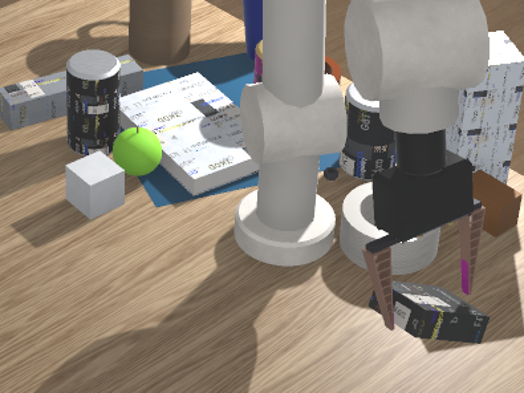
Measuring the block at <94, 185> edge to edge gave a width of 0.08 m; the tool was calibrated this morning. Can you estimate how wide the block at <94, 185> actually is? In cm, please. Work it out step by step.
Actual size = 8.0 cm, as given
So the width is 8.0 cm.
